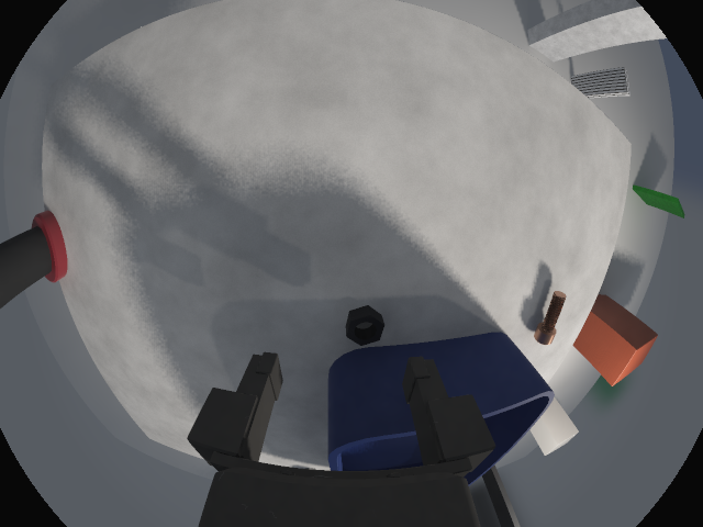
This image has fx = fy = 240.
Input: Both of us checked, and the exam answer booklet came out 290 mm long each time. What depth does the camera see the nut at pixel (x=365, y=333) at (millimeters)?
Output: 181 mm
